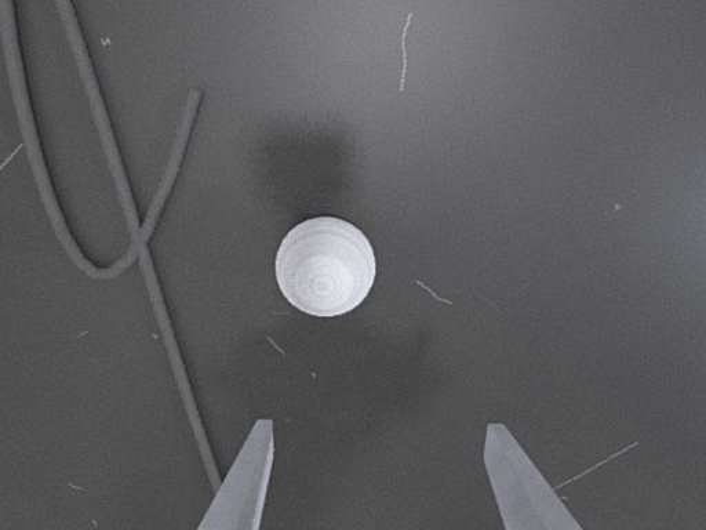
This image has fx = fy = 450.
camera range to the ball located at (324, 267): 0.173 meters
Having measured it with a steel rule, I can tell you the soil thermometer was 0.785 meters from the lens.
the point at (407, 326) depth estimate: 0.23 meters
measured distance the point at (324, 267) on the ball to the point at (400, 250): 0.054 meters
